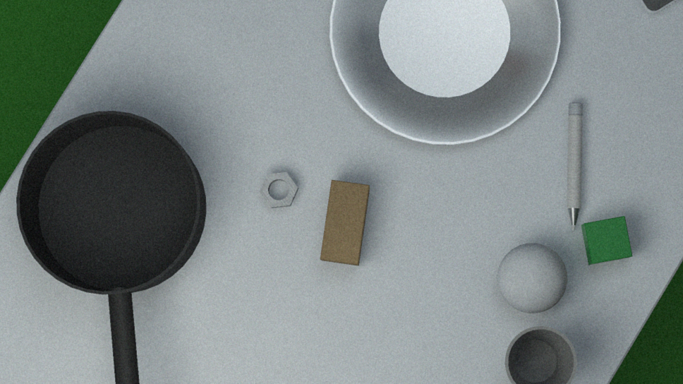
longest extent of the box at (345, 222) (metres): 0.08
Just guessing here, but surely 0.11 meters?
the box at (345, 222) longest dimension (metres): 0.08
